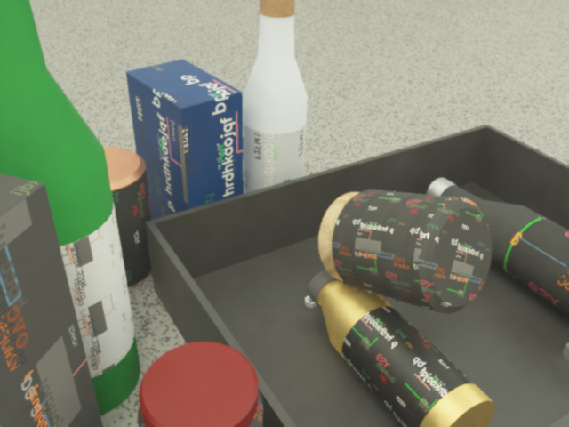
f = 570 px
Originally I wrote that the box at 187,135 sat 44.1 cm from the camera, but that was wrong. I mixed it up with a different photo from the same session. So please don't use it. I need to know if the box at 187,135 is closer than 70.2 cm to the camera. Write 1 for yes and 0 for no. 1
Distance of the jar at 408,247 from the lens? 36.6 cm
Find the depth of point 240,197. 50.3 cm
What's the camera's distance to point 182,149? 46.5 cm
